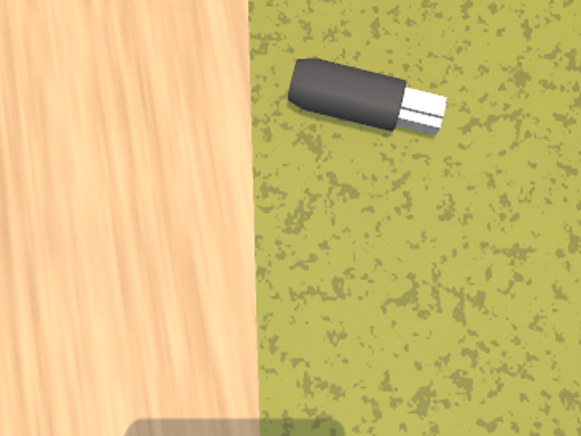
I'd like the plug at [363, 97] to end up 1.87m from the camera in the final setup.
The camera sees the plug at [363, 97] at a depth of 0.245m.
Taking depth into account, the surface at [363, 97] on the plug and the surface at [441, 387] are 0.101m apart.
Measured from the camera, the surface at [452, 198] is 0.249m away.
